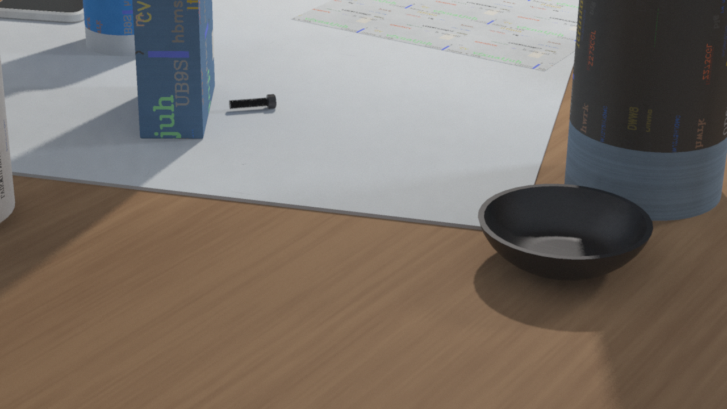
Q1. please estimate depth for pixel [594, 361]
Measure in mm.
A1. 639 millimetres

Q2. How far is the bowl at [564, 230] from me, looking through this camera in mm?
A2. 748 millimetres

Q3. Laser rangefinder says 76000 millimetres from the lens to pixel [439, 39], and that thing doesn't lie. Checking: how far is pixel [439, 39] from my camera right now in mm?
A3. Roughly 1039 millimetres. The 76000 millimetres figure must have the wrong number or unit.

